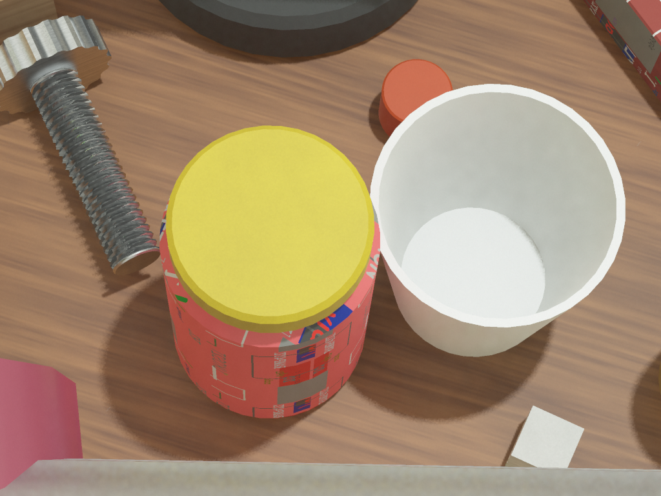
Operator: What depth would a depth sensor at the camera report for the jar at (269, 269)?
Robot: about 0.655 m
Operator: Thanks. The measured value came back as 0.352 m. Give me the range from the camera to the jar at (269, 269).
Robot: 0.352 m
